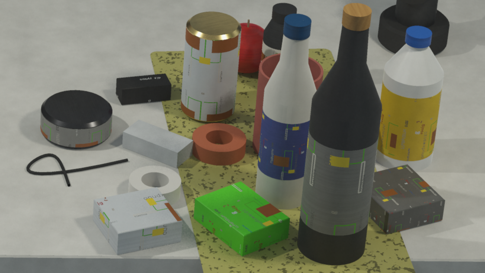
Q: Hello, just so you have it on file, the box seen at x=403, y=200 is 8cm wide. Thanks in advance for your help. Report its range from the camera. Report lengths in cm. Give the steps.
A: Physical span ~ 8.0 cm (given)
Endpoints: (370, 205), (434, 189)
Apparent span = sqrt((434 - 370)**2 + (205 - 189)**2) = 66 px
Focal length ~ 2240 px
Distance from the camera = focal length * physical span / apparent span = 2240 * 8.0 / 66 = 271.5 cm
